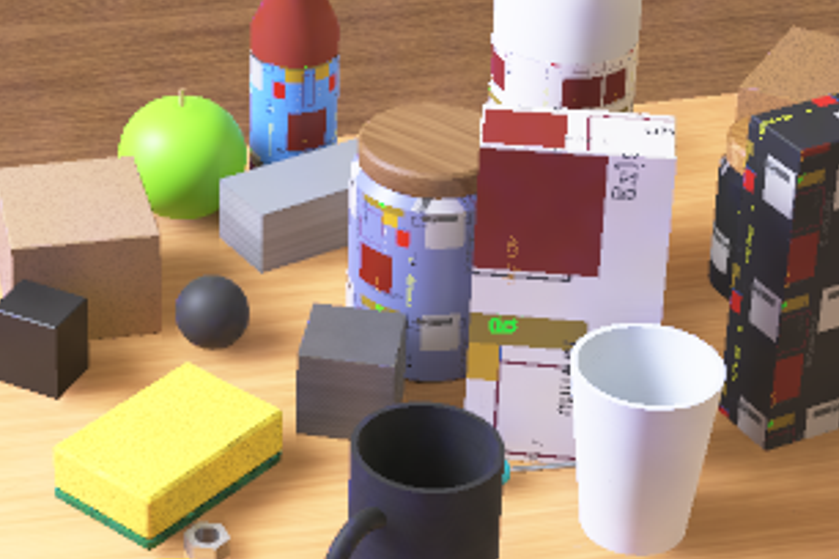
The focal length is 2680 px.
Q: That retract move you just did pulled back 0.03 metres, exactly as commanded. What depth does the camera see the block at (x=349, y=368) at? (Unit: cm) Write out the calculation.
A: Real size ≈ 5.3 cm
Edges: (298, 367), (404, 380)
Apparent size = √((404 − 298)² + (380 − 367)²) = 107 px
Distance from the camera = focal length × real size / apparent size = 2680 × 5.3 / 107 = 132.7 cm
